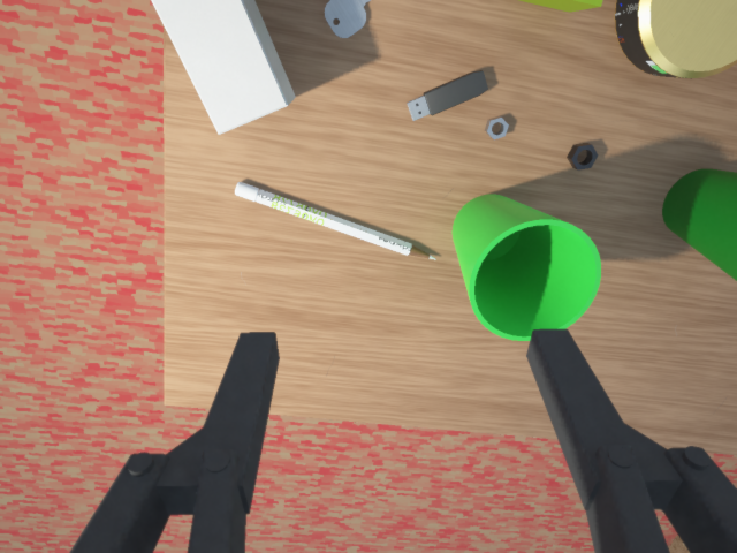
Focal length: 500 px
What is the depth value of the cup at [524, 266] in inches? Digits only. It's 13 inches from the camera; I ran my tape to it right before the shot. 13
